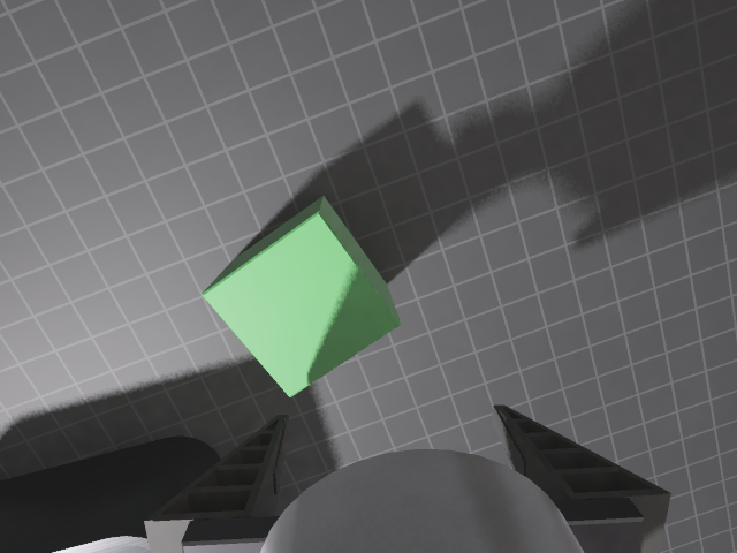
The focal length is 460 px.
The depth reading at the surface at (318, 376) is 148 millimeters.
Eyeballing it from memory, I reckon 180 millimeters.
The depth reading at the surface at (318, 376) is 148 millimeters.
